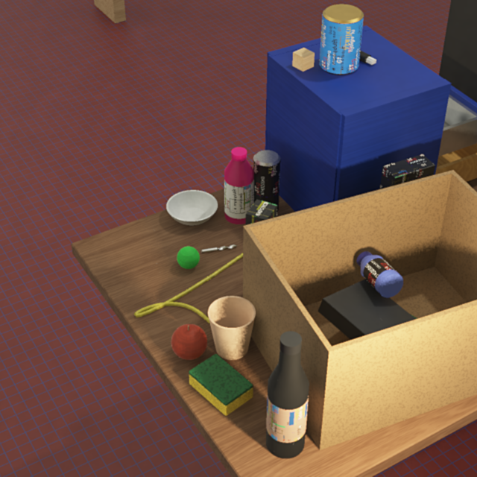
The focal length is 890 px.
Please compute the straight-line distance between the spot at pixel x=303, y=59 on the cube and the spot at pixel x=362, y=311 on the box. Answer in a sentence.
The spot at pixel x=303, y=59 on the cube and the spot at pixel x=362, y=311 on the box are 49 centimetres apart.
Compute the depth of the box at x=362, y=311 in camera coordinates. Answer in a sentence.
The camera is separated from the box at x=362, y=311 by 147 centimetres.
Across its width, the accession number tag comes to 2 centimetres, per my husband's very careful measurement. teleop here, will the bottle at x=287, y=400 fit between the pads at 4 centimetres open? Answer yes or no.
no
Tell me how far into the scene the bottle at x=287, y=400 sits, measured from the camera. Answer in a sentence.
Along the camera's viewing axis, the bottle at x=287, y=400 is 127 centimetres out.
